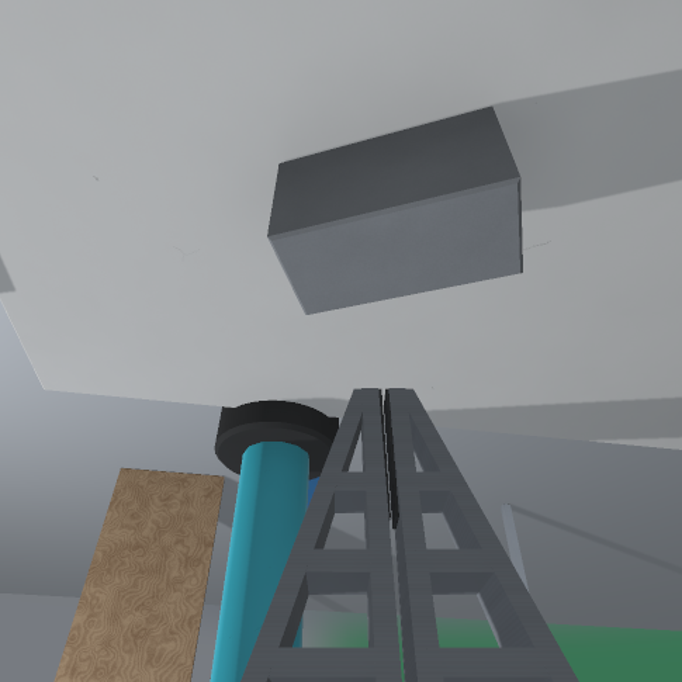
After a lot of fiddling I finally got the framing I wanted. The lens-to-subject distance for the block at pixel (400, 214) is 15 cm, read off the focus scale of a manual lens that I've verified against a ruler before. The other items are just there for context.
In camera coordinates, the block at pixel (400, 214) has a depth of 15 cm.
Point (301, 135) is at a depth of 18 cm.
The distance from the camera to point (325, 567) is 7 cm.
